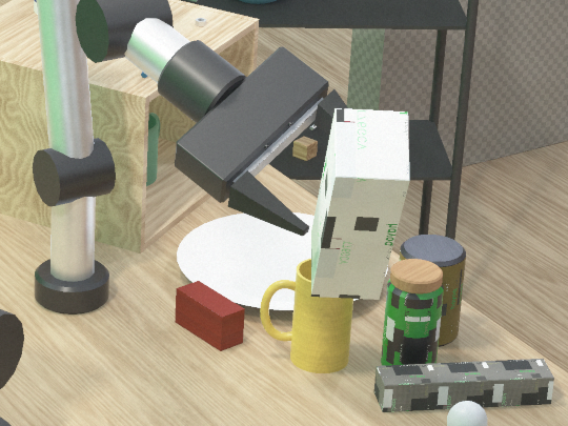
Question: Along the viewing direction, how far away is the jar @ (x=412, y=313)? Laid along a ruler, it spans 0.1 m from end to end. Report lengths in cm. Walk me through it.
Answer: Actual size ≈ 10.0 cm (from the question)
Edge pixels: (408, 364), (418, 258)
Size in pixels = √((418 - 408)² + (364 - 258)²) = 106 px
Focal length ≈ 2300 px
Depth = focal length × actual size / size in pixels = 2300 × 10.0 / 106 = 217.0 cm
